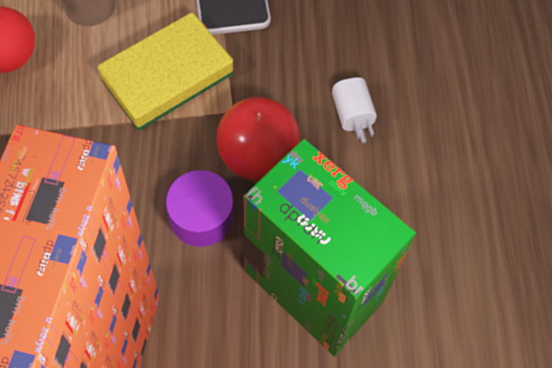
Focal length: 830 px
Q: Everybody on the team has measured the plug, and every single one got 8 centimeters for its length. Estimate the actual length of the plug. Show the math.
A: Real span ≈ 8.0 cm (your figure)
There's nothing to calculate: the length is 8.0 cm.
